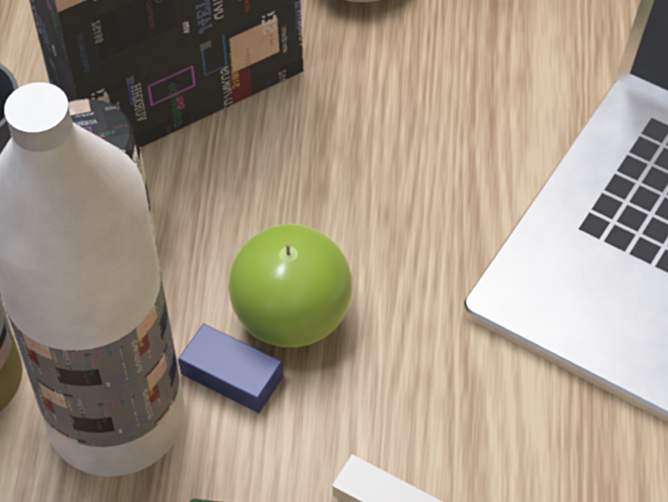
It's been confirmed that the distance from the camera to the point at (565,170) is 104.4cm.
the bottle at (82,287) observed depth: 78cm.
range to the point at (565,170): 104.4cm.
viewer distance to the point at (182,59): 102.7cm.
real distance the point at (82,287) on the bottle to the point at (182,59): 28.3cm.
